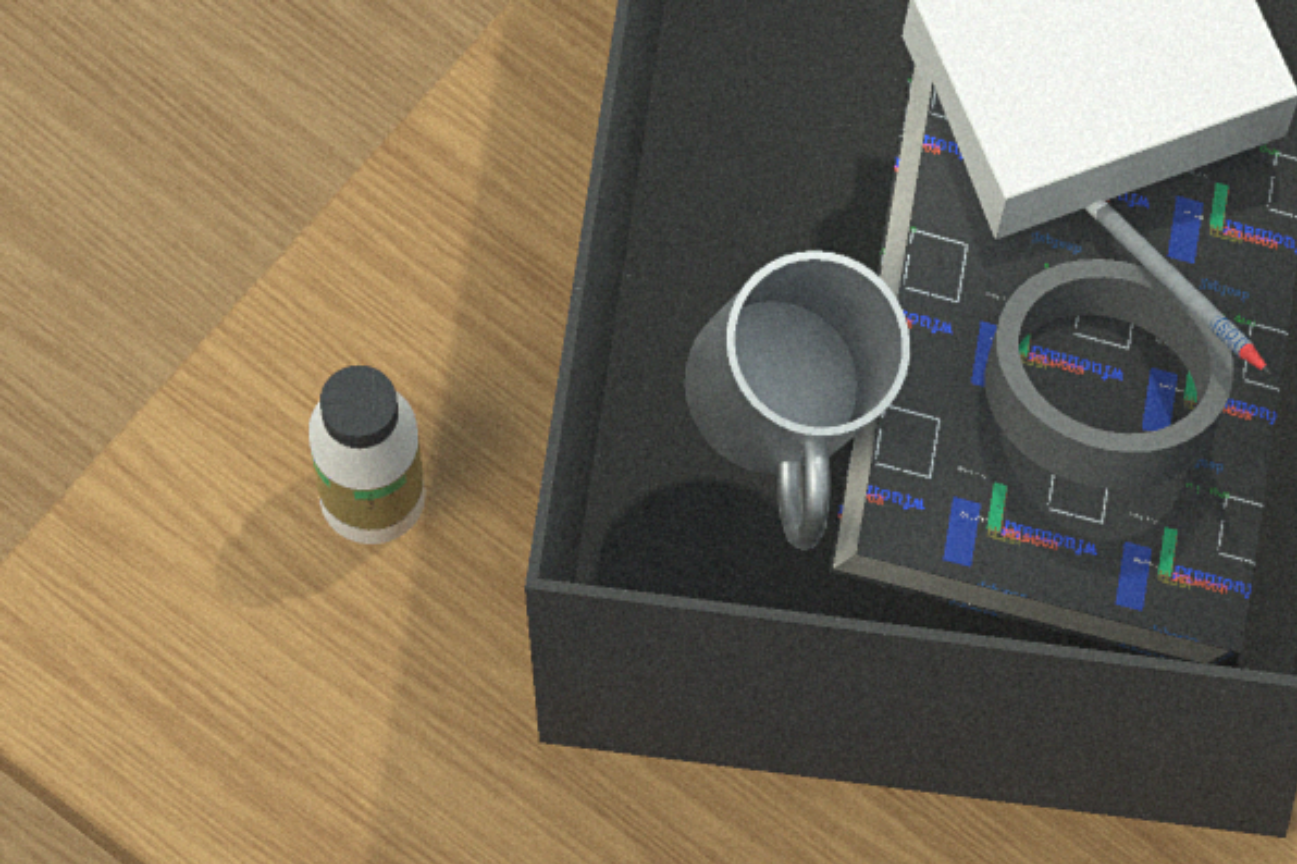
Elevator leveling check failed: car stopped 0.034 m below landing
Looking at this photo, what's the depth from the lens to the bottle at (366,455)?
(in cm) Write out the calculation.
Physical span ~ 4.1 cm
Edges: (315, 462), (418, 447)
Apparent span = sqrt((418 - 315)**2 + (462 - 447)**2) = 104 px
Focal length ~ 6470 px
Depth = focal length * physical span / apparent span = 6470 * 4.1 / 104 = 255.1 cm
